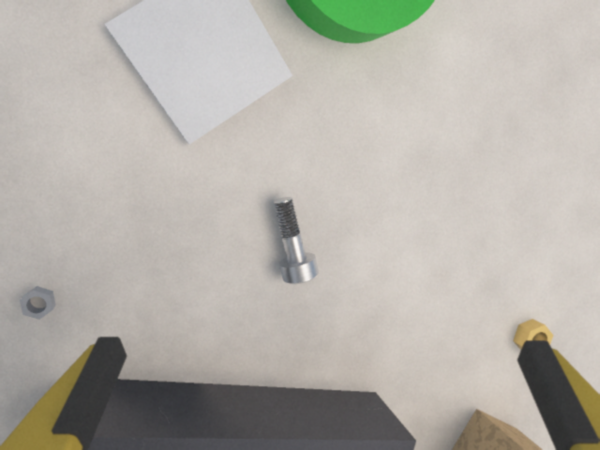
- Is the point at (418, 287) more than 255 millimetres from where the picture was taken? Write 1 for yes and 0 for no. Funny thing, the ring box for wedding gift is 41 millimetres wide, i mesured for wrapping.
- 0.
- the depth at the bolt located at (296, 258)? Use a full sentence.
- Seen from the camera, the bolt located at (296, 258) lies at a depth of 177 millimetres.
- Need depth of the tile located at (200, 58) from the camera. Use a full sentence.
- The tile located at (200, 58) has a depth from the camera of 158 millimetres.
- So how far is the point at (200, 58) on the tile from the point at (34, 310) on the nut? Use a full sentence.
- The Euclidean distance from the point at (200, 58) on the tile to the point at (34, 310) on the nut measures 108 millimetres.
